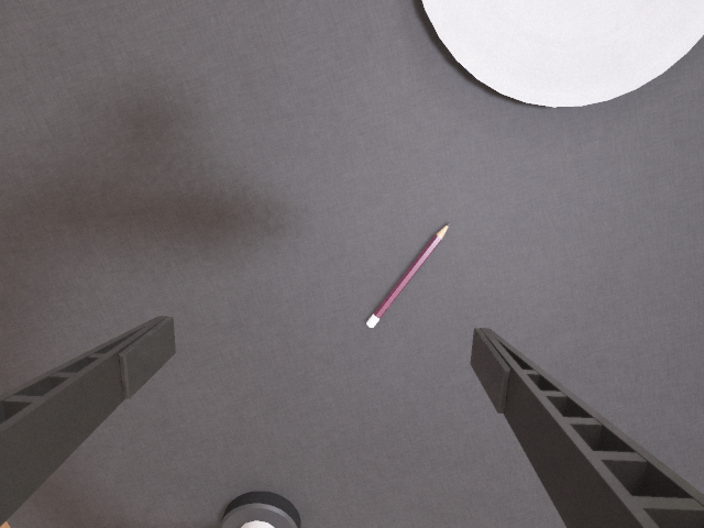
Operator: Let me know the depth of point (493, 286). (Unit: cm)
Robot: 39.4 cm
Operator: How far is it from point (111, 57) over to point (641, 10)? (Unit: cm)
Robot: 44.2 cm
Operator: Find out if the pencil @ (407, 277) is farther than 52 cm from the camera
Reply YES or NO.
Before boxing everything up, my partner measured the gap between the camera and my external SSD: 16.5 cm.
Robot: NO
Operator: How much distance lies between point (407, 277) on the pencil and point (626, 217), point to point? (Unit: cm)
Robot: 21.2 cm
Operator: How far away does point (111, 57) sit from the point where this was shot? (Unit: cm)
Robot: 34.2 cm
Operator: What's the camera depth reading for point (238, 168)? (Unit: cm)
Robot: 36.5 cm
